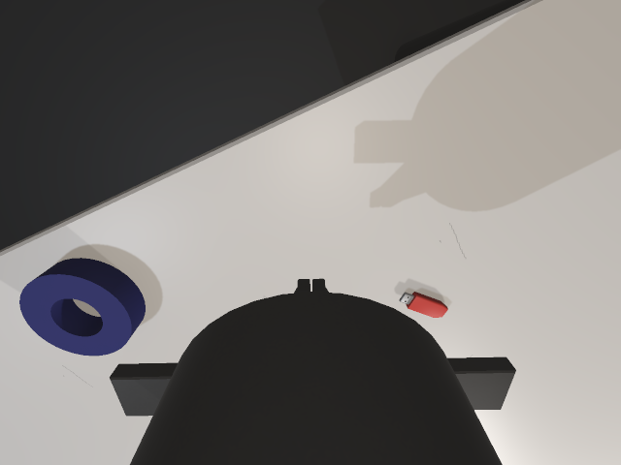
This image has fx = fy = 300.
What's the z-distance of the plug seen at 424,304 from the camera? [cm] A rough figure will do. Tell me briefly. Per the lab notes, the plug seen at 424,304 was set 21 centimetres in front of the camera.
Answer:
The plug seen at 424,304 is at a depth of 21 centimetres.
